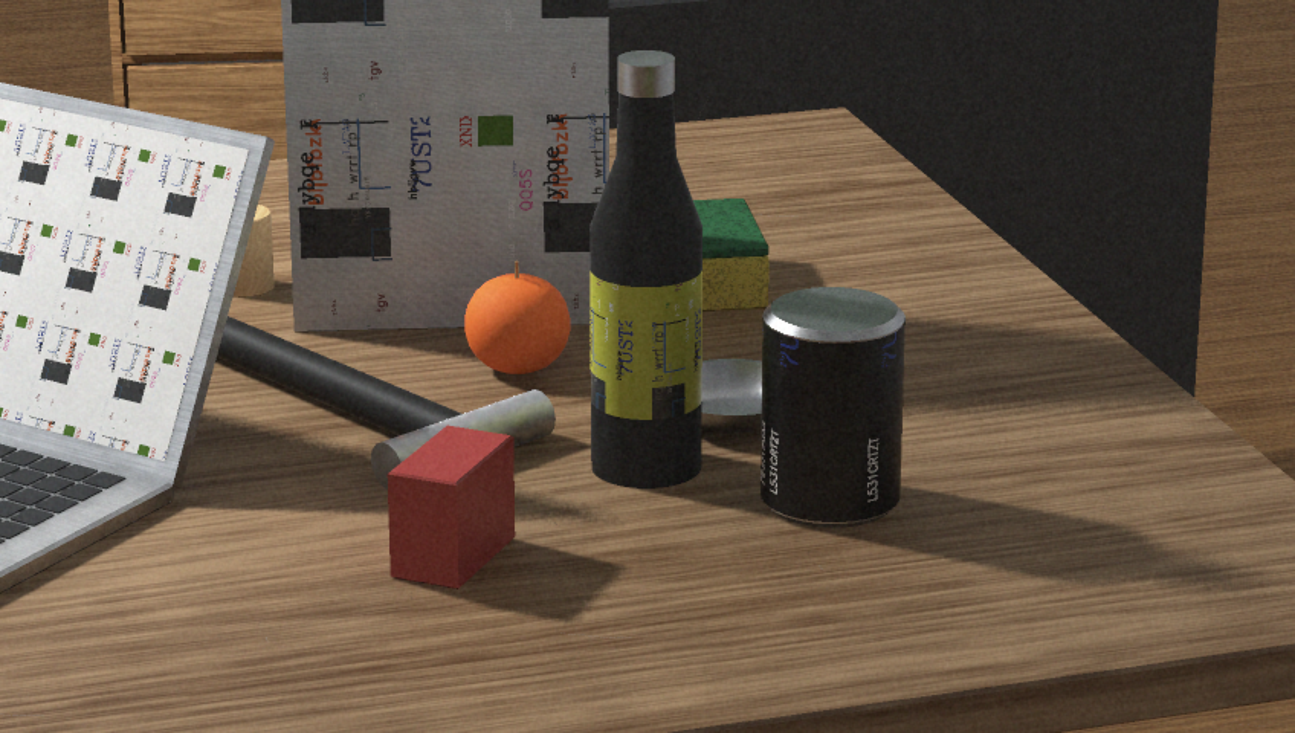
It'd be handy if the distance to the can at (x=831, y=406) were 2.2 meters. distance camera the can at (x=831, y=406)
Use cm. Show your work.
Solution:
True size ≈ 7.2 cm
Edge pixels: (763, 406), (902, 408)
Apparent size = √((902 - 763)² + (408 - 406)²) = 139 px
Focal length ≈ 3530 px
Distance = focal length × true size / apparent size = 3530 × 7.2 / 139 = 182.8 cm
